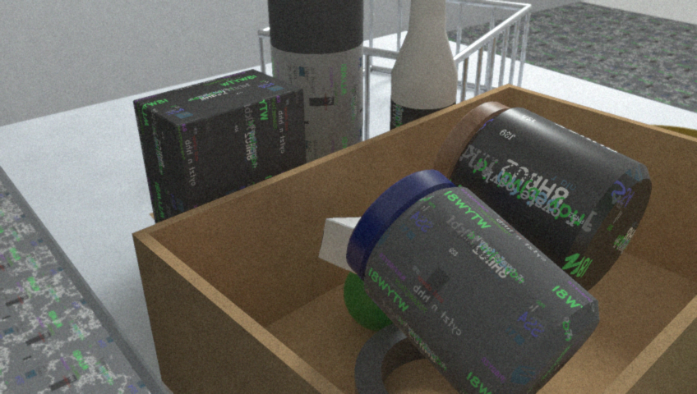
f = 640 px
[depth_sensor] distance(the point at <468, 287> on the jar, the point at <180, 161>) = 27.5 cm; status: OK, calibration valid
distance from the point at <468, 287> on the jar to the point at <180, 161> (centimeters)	27.5
